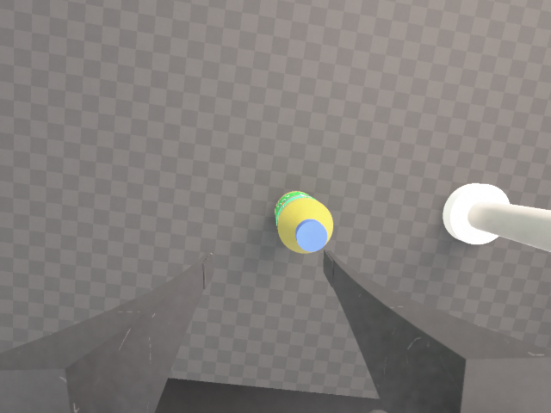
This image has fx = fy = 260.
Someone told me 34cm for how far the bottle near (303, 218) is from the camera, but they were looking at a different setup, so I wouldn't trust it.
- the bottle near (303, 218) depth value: 27.1cm
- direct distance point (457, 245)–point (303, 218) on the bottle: 29.7cm
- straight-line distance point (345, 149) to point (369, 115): 5.8cm
